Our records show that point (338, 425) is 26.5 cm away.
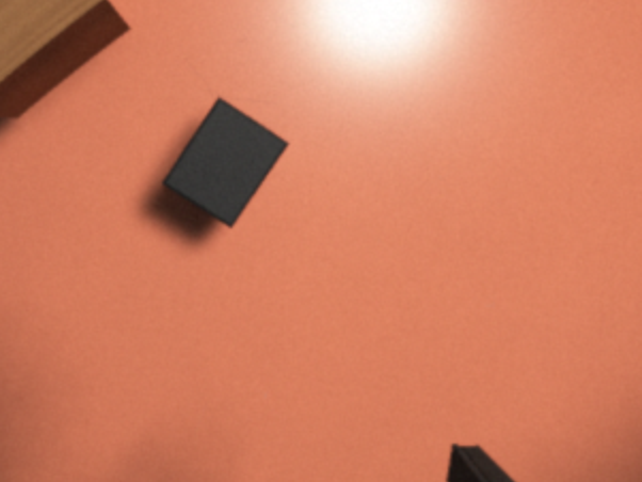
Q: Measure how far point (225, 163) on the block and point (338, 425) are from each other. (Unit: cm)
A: 12.9 cm
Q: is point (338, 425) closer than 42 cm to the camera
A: Yes
